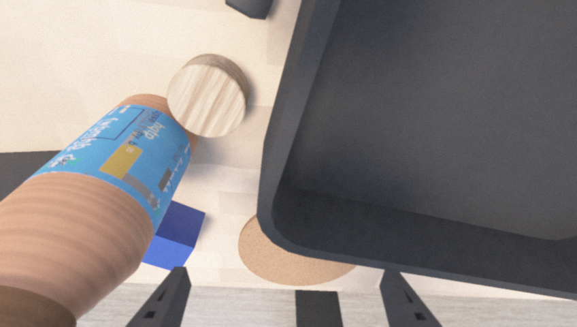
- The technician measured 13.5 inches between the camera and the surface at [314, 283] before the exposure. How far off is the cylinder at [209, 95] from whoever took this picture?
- The camera is 6.9 inches from the cylinder at [209, 95].
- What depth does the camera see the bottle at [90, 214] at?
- 4.5 inches.
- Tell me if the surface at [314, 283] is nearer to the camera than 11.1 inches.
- nope
